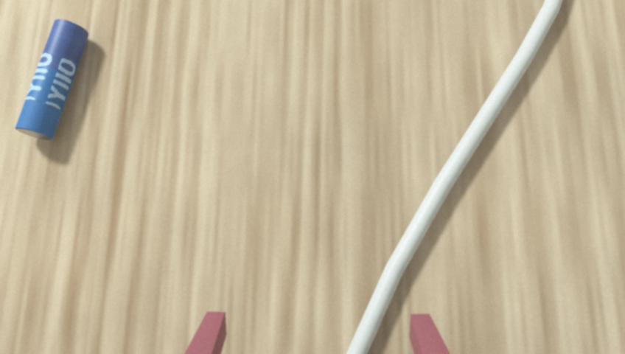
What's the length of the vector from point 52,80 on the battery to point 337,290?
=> 5.7 inches.
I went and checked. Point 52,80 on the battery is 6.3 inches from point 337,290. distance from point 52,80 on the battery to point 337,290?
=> 6.3 inches.
